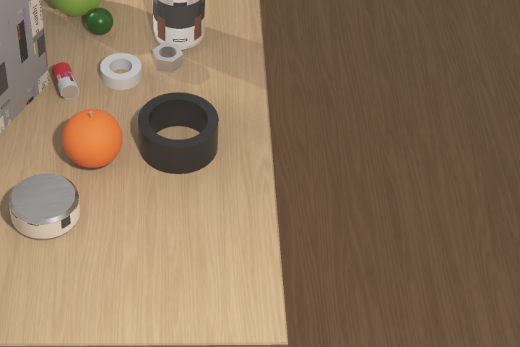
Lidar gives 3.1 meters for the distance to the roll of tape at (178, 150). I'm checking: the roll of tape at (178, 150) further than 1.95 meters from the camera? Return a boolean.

True

